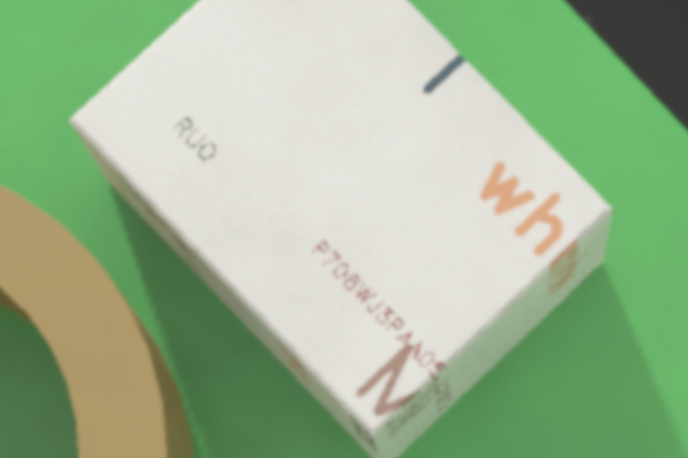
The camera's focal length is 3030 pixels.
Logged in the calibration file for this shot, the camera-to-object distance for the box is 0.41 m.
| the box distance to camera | 0.41 m. |
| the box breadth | 0.046 m. |
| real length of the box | 0.065 m. |
